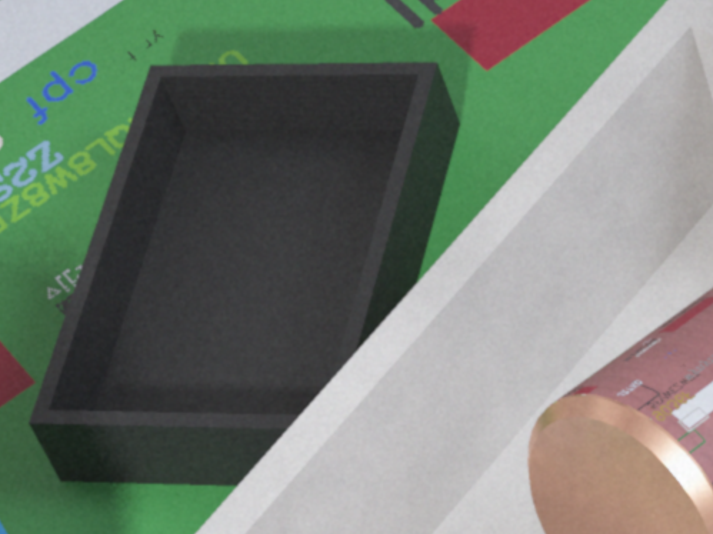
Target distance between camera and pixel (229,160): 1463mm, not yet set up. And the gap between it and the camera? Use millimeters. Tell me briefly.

Pixel (229,160) has a depth from the camera of 1303mm.

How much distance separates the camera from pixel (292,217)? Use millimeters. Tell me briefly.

The camera sees pixel (292,217) at a depth of 1279mm.

